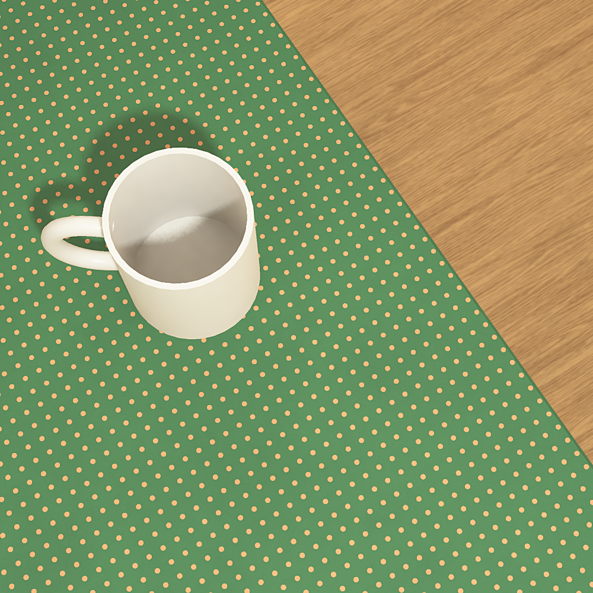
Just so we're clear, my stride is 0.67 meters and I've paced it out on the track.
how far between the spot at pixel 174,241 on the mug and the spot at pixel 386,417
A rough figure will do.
0.15 meters
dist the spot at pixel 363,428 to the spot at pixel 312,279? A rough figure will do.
0.09 meters
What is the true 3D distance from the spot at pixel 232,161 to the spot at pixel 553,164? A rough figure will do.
0.92 meters
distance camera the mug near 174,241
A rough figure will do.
0.66 meters
